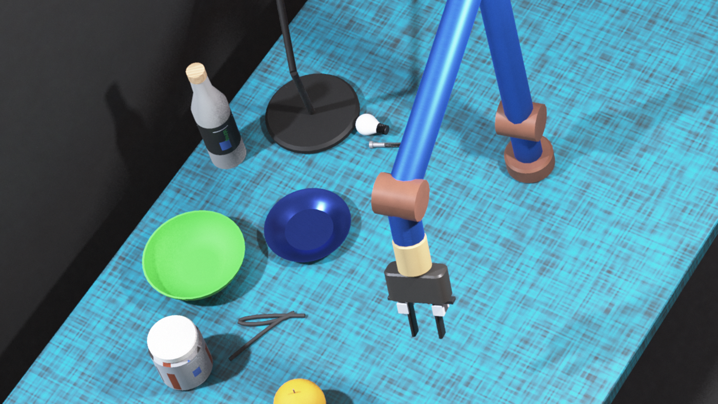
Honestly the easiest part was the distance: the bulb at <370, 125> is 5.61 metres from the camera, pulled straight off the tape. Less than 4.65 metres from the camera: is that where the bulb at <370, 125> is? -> No
